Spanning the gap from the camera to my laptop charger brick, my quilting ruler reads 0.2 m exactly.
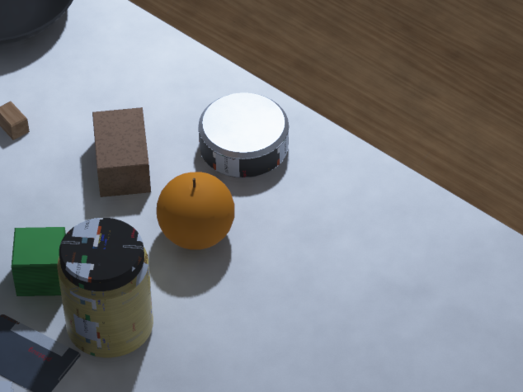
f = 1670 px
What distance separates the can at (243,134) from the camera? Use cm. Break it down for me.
Actual span ~ 8.3 cm
Endpoints: (199, 135), (288, 135)
Span in the image = 288 - 199 = 89 px
Depth = focal length * actual span / span in the image = 1670 * 8.3 / 89 = 155.7 cm
